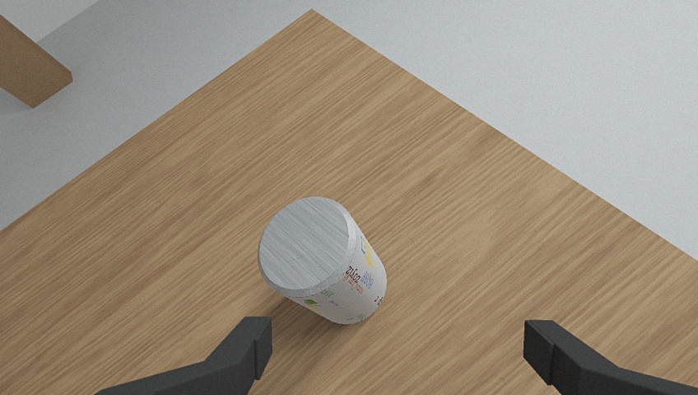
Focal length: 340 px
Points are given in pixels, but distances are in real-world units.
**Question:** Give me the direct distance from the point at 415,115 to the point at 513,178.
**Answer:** Approximately 0.134m

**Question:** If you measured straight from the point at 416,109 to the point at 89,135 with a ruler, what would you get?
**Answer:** Approximately 2.337m

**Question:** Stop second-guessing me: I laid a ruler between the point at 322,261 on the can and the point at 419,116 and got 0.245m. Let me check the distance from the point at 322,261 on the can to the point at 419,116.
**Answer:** 0.245m

